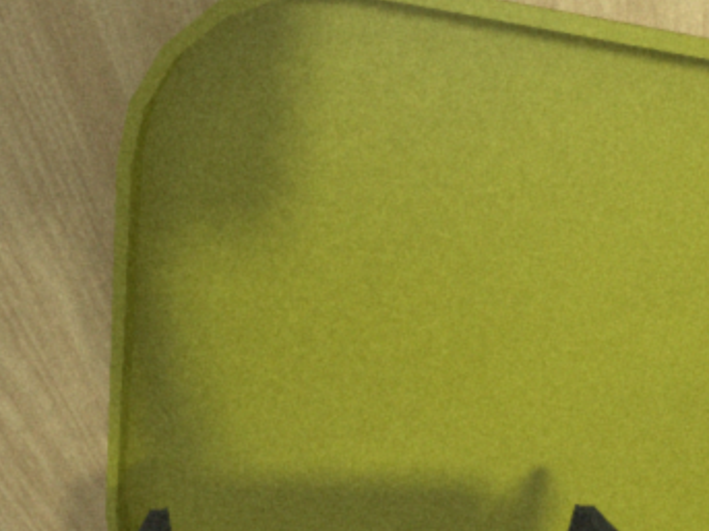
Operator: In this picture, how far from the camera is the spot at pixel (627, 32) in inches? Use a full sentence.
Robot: The range from the camera to the spot at pixel (627, 32) is 3.9 inches.
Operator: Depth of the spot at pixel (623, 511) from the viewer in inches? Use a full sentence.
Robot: The z-distance from the camera to the spot at pixel (623, 511) is 6.4 inches.
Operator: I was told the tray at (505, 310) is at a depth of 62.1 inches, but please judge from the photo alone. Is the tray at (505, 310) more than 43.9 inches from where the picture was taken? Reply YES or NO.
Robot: NO
